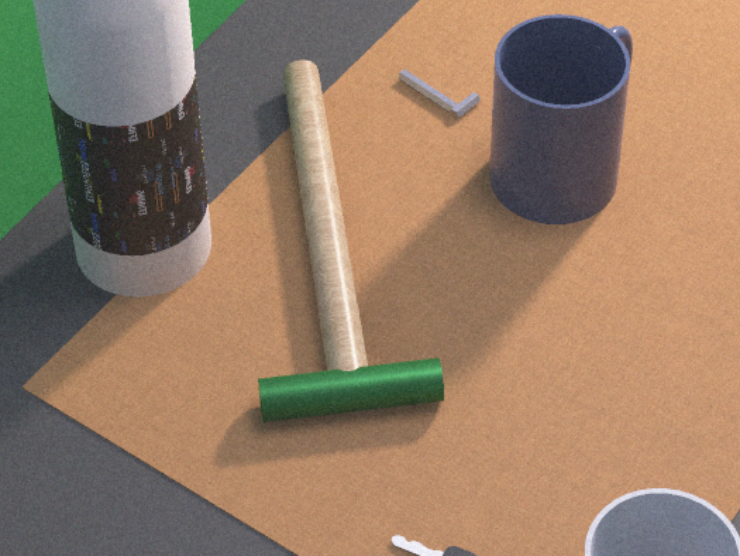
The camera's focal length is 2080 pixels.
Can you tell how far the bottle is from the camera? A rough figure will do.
1.19 m
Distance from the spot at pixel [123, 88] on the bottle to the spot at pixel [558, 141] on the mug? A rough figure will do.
0.29 m
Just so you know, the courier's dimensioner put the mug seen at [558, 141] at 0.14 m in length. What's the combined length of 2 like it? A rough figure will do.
0.28 m
